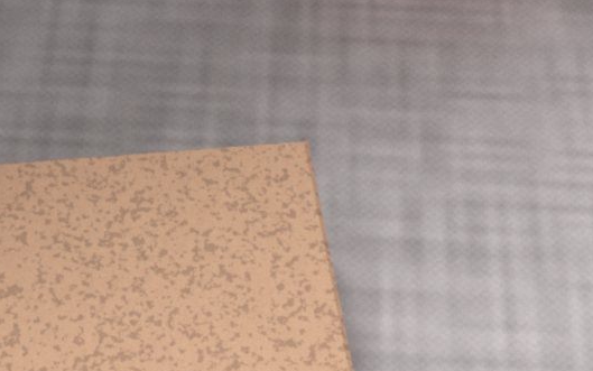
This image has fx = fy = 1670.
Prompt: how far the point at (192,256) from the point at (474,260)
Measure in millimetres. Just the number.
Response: 56

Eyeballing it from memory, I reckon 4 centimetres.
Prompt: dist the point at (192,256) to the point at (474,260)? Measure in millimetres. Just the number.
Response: 56

